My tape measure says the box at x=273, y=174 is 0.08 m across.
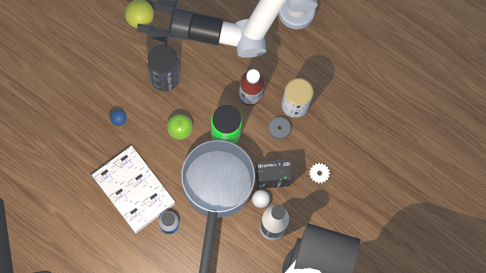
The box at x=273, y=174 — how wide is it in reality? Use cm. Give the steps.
True size ≈ 8.0 cm (from the question)
So the width is 8.0 cm.
